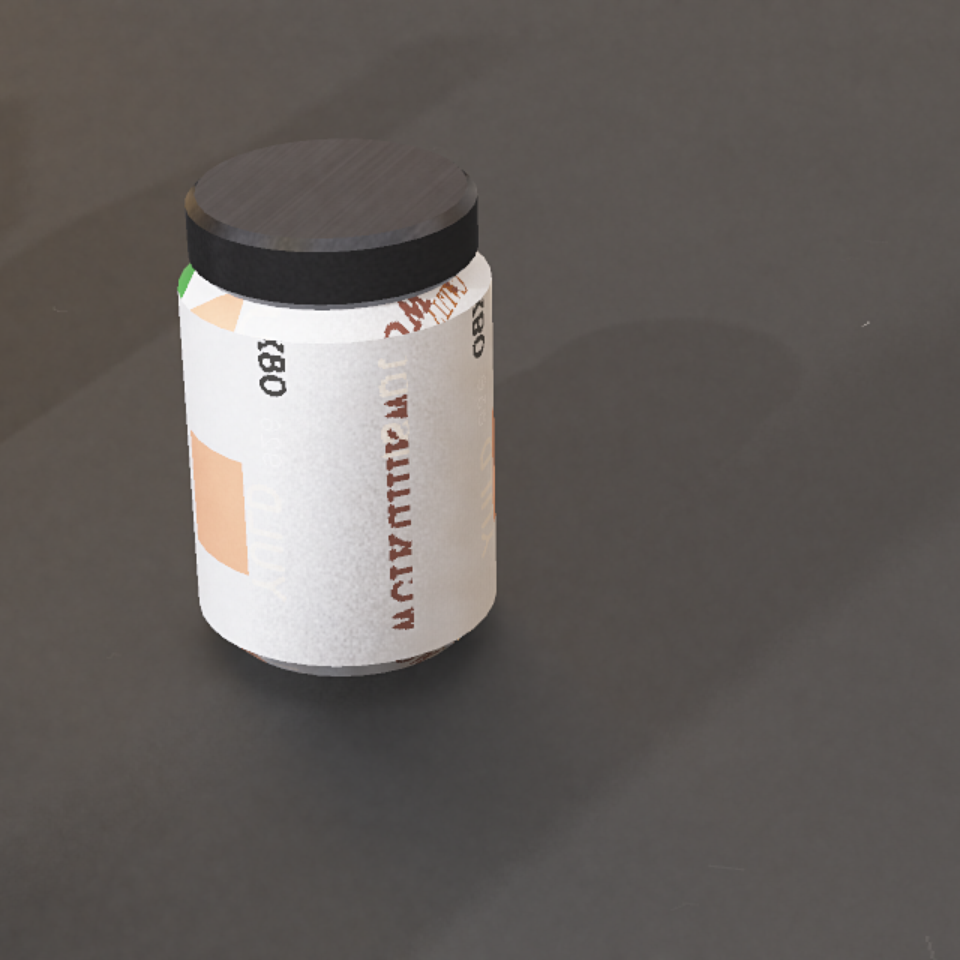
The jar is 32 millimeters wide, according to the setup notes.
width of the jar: 32 millimeters.
